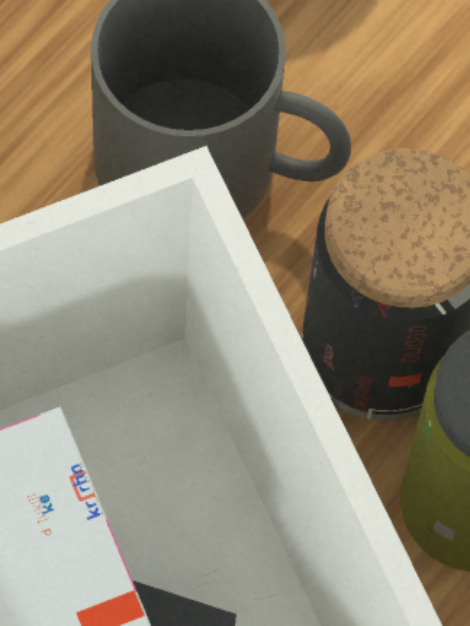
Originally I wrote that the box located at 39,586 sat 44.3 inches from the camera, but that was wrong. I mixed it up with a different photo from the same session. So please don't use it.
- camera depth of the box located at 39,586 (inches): 43.2
